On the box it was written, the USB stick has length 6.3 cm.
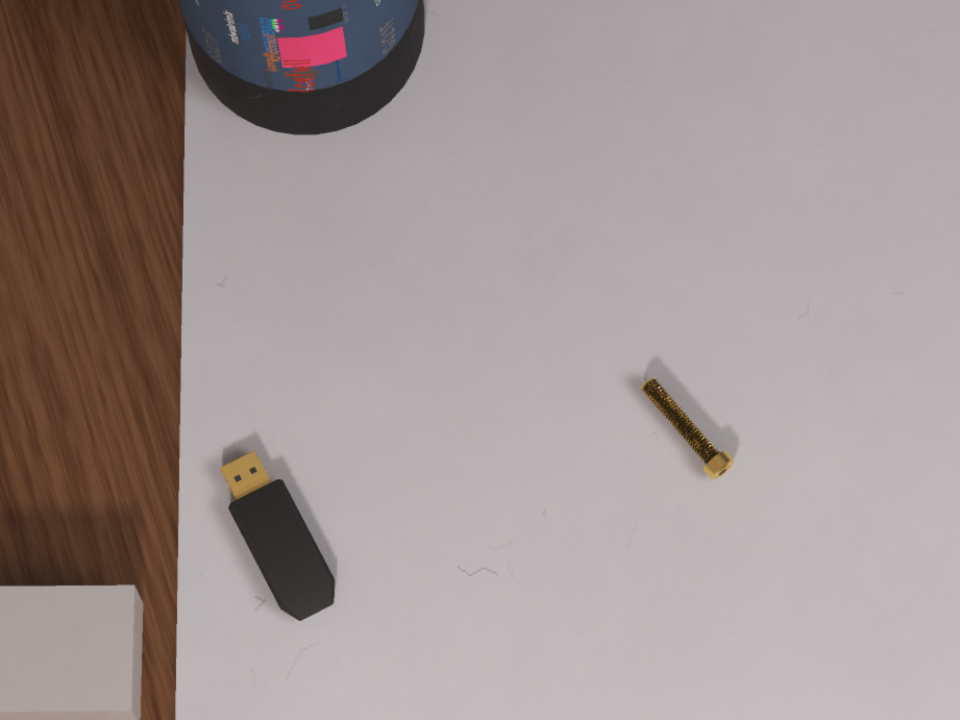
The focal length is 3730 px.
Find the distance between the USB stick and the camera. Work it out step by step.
Actual size = 6.3 cm (as stated)
Edge pixels: (237, 458), (316, 612)
Apparent size = √((316 − 237)² + (612 − 458)²) = 173 px
Depth = focal length × actual size / apparent size = 3730 × 6.3 / 173 = 135.8 cm
